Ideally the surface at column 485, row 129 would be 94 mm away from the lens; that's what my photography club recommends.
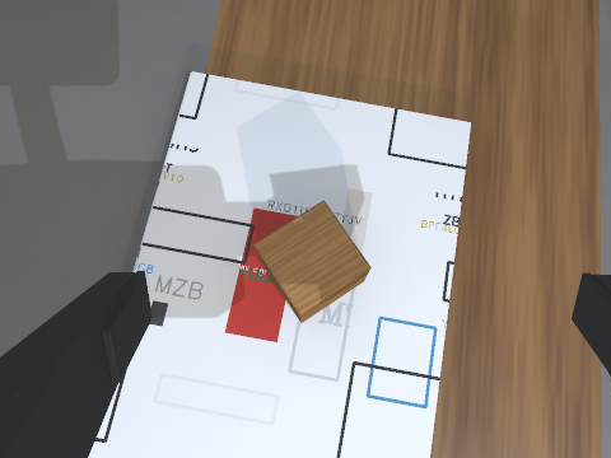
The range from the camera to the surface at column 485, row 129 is 311 mm.
